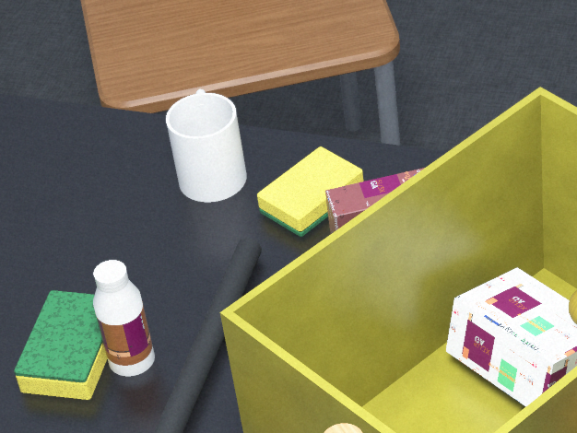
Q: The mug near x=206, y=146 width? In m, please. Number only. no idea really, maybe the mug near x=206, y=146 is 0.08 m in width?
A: 0.07
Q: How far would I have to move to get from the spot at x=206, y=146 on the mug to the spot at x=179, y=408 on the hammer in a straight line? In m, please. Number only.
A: 0.31
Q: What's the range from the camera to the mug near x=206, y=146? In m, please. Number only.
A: 1.91
